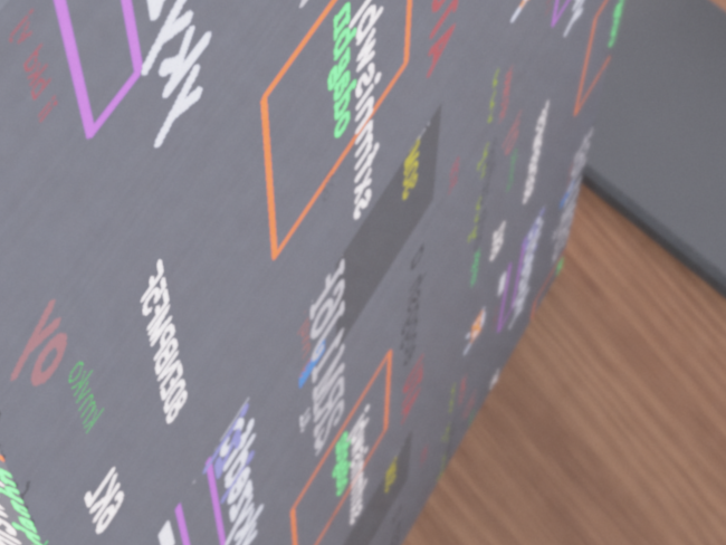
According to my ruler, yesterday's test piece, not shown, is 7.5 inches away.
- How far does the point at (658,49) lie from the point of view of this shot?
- 18.7 inches
